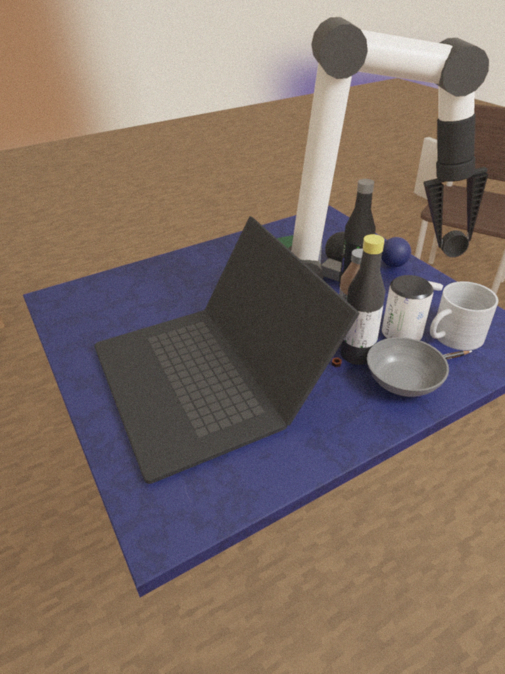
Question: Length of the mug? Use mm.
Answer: Approx. 128 millimeters

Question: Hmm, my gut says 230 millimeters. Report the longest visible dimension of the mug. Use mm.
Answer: Approx. 128 millimeters

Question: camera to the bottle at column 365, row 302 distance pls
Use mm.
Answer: Approx. 791 millimeters

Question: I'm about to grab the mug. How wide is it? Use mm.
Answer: Approx. 89 millimeters

